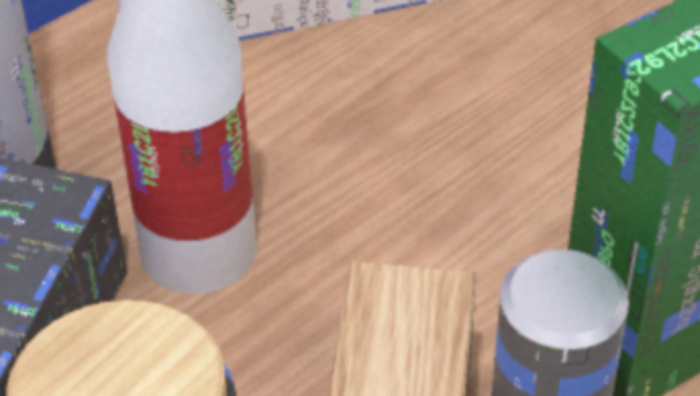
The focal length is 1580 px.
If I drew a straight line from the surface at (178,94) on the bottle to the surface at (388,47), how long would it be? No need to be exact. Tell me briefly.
It's about 25 cm.
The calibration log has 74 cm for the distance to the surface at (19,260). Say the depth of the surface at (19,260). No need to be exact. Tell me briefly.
Depth: 74 cm.
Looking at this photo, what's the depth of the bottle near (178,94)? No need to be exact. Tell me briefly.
That's 72 cm.
